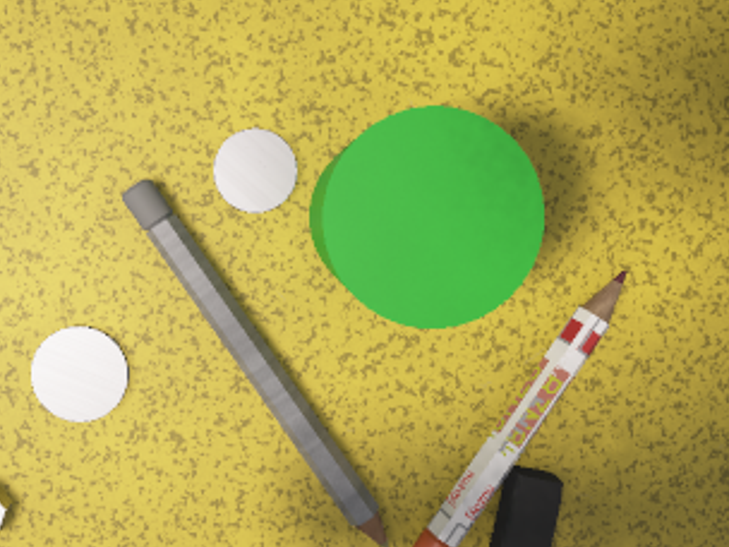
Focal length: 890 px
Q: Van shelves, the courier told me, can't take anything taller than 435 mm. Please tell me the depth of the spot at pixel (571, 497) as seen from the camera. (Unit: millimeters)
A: 231 mm.
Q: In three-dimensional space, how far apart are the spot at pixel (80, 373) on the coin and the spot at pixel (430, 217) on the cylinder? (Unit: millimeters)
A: 102 mm.
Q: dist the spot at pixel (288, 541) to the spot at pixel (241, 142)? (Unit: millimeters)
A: 100 mm.
